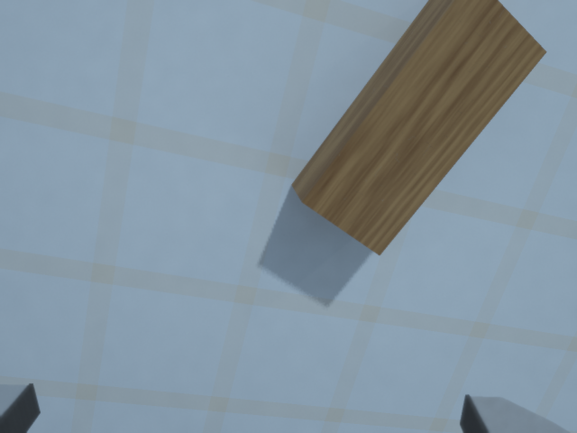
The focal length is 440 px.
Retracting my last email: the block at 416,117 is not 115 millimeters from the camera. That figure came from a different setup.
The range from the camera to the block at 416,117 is 144 millimeters.
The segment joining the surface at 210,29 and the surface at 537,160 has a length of 139 millimeters.
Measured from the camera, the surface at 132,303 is 175 millimeters away.
